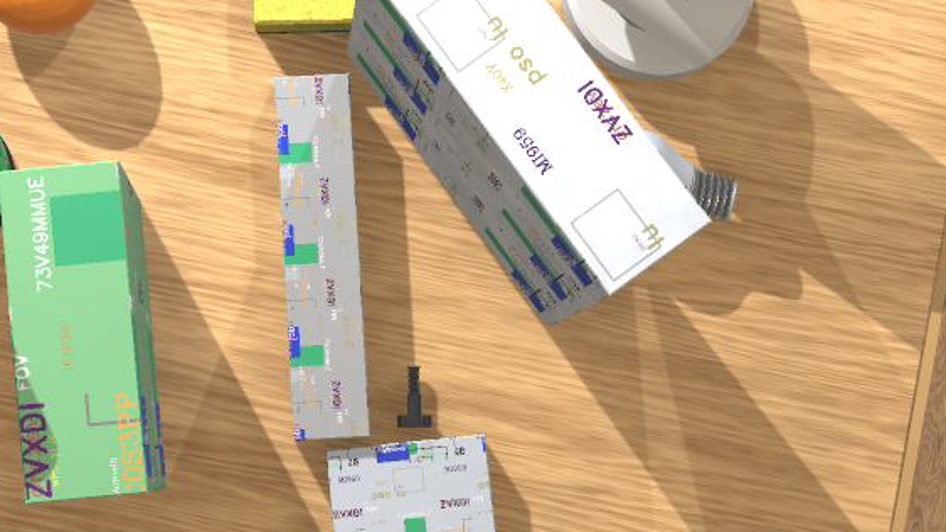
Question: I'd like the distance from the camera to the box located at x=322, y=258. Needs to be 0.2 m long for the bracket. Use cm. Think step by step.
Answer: True size ≈ 20.2 cm
Edge pixels: (312, 77), (332, 438)
Size in the image = √((332 − 312)² + (438 − 77)²) = 362 px
Focal length ≈ 2860 px
Depth = focal length × true size / size in the image = 2860 × 20.2 / 362 = 159.6 cm
